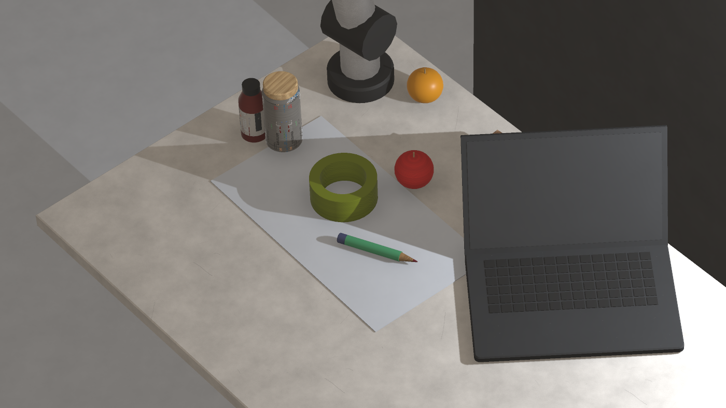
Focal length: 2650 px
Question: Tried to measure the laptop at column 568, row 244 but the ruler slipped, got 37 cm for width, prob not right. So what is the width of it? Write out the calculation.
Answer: Distance: about 421.4 cm
Edges: (464, 249), (667, 238)
Size in pixels = sqrt((667 - 464)^2 + (249 - 238)^2) = 203 px
True size = distance * size in pixels / focal length = 421.4 * 203 / 2650 = 32.3 cm
